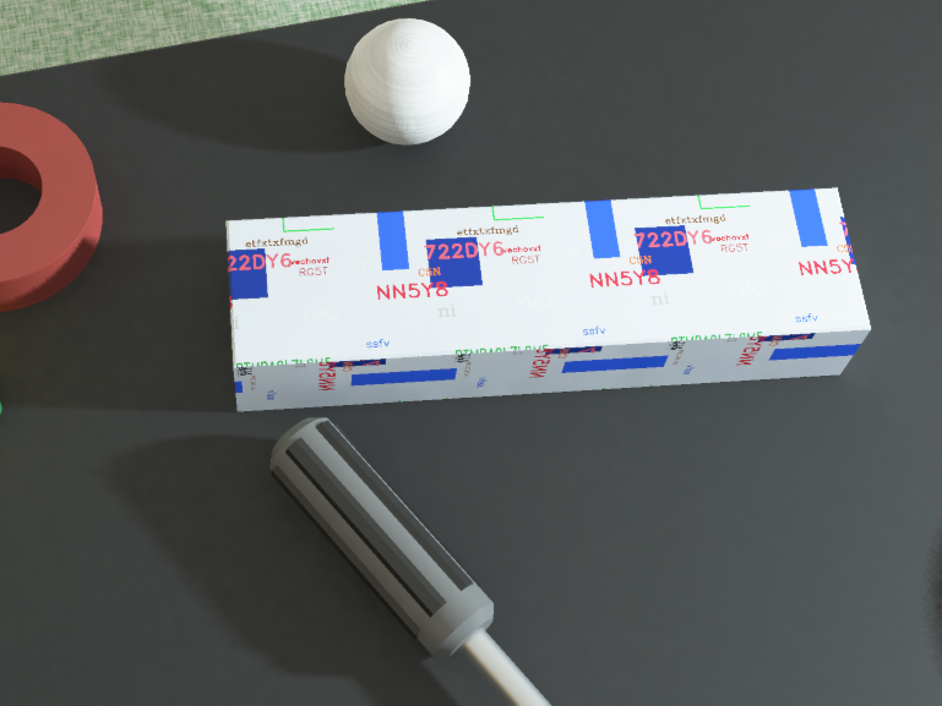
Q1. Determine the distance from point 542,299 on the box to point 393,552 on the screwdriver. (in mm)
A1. Roughly 86 millimetres.

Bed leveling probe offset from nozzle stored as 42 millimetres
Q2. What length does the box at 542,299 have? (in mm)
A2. I'd put the box at 542,299 at 184 millimetres.

